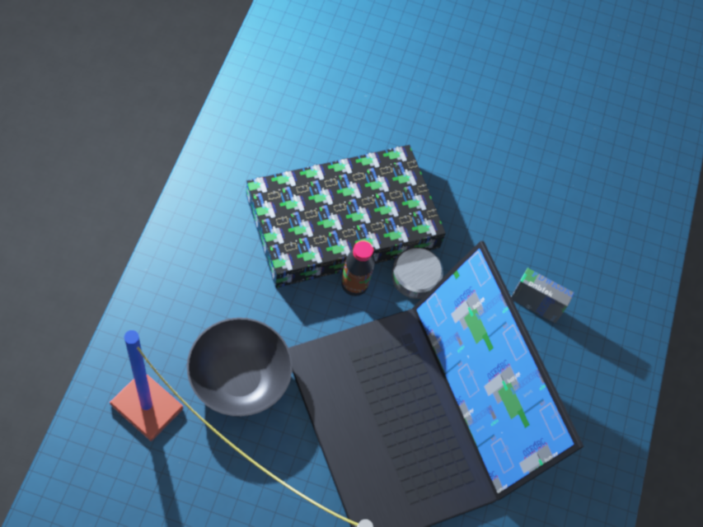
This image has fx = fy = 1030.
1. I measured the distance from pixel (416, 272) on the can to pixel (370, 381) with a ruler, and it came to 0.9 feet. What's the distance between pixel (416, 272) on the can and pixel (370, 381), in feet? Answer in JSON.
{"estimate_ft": 0.9}
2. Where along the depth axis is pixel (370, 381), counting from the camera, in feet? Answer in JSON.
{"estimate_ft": 7.2}
